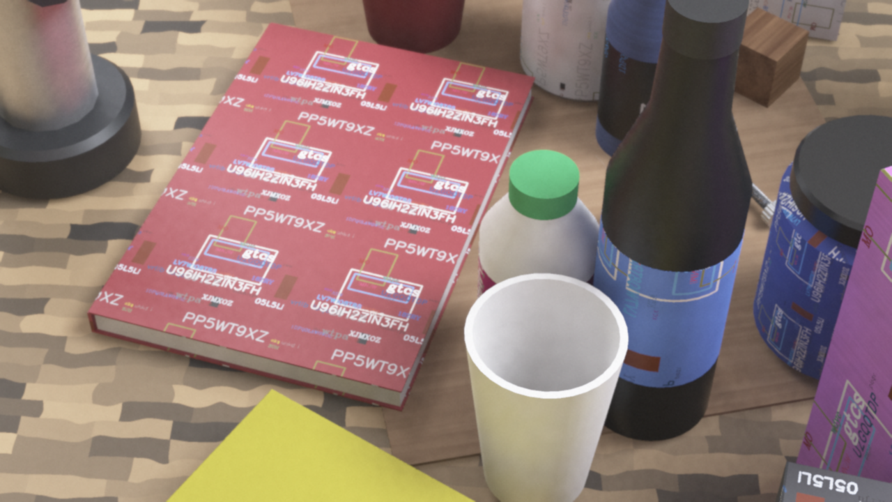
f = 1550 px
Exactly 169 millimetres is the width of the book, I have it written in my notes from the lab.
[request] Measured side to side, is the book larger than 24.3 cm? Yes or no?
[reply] No
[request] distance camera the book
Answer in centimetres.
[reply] 82.6 cm
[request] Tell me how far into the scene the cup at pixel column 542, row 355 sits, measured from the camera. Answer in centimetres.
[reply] 71.3 cm
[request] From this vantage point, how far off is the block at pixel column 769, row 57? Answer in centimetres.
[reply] 88.8 cm
